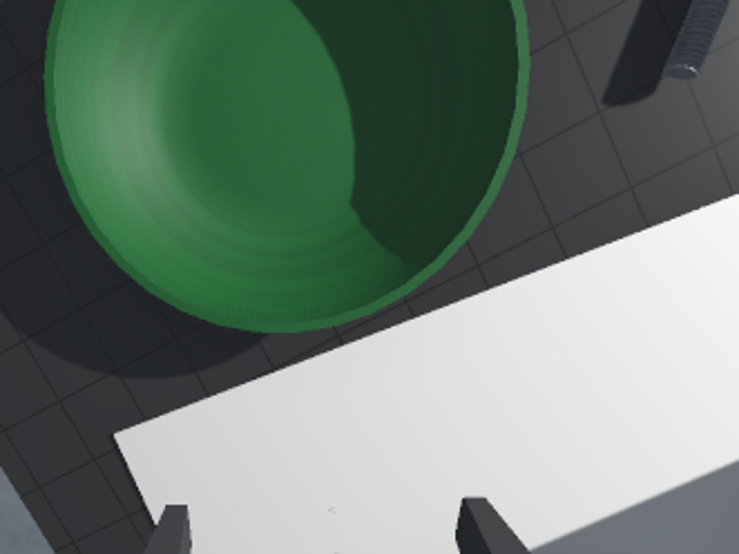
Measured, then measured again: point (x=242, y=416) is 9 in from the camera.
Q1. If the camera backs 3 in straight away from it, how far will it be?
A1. It works out to 12 in.

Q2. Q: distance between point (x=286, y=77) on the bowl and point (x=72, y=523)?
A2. It comes to 8 in.

